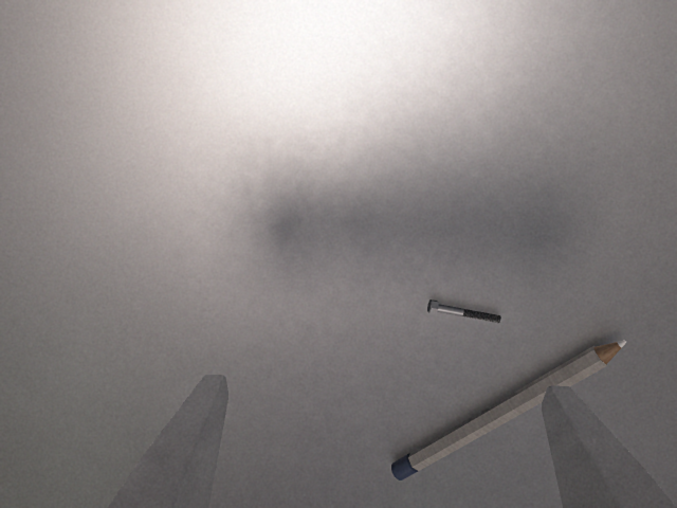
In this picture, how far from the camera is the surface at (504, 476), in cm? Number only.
25.6
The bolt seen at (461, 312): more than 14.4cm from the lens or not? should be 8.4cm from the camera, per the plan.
Yes.
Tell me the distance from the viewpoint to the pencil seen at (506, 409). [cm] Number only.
21.7
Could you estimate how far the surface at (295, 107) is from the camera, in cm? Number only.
15.6
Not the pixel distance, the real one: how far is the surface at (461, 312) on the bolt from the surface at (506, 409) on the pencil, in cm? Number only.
5.4
